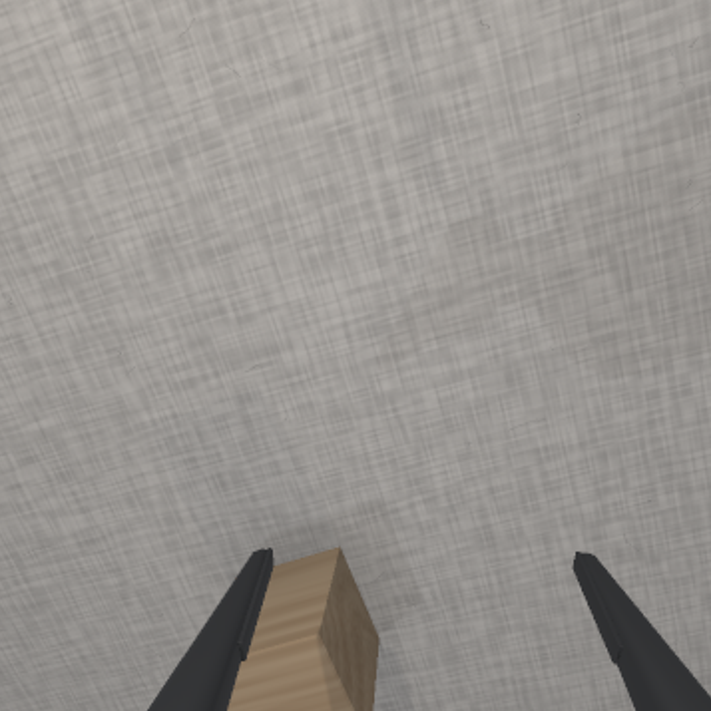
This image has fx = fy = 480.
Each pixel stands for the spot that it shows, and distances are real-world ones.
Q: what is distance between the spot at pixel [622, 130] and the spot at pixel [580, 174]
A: Approx. 2.2 cm.
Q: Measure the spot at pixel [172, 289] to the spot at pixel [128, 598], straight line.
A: Approx. 16.4 cm.
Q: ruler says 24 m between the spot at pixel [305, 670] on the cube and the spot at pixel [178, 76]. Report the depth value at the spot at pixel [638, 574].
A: Approx. 22.2 cm.
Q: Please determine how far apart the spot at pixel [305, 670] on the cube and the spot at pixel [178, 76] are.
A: It looks closer to 23.8 cm, so I'd double-check that 24 m.
